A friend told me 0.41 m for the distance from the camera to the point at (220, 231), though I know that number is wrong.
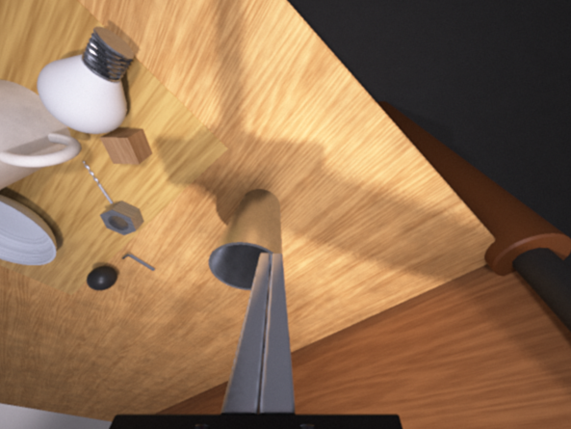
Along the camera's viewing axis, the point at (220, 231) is 0.327 m out.
